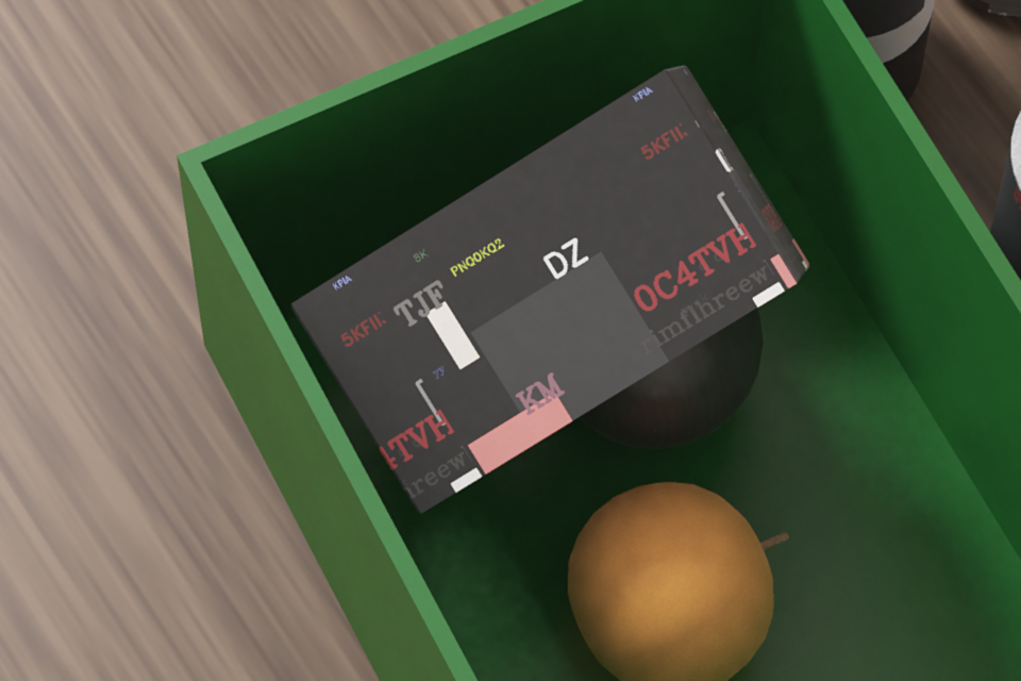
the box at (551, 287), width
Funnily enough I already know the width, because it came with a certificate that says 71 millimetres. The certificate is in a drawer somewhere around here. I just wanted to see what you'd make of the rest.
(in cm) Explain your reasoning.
True size = 7.1 cm (as stated)
There's nothing to calculate: the width is 7.1 cm.
